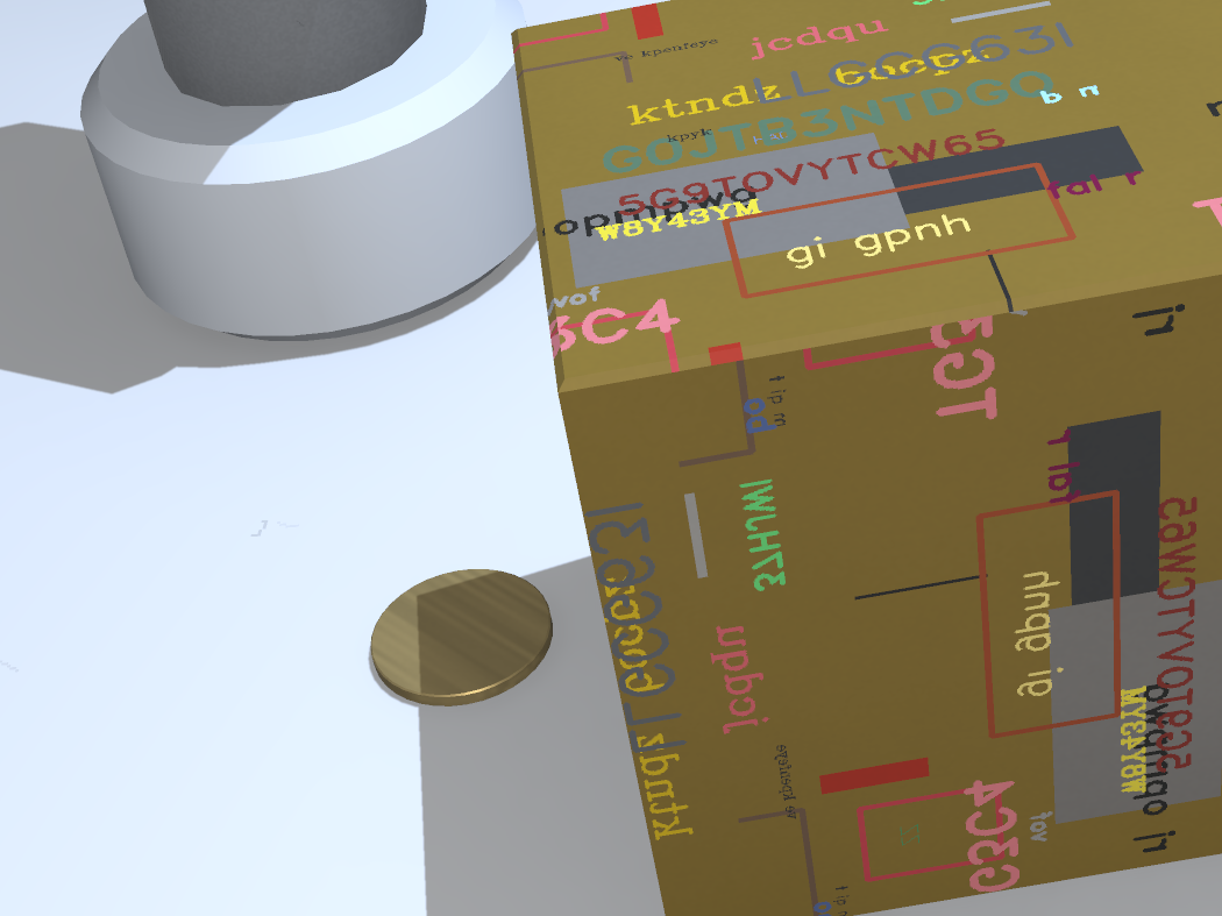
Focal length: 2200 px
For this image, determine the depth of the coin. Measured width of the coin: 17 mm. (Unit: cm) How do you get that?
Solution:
Physical size = 1.7 cm (your figure)
Edges: (372, 659), (549, 615)
Size in pixels = √((549 − 372)² + (659 − 615)²) = 182 px
Depth = focal length × physical size / size in pixels = 2200 × 1.7 / 182 = 20.5 cm
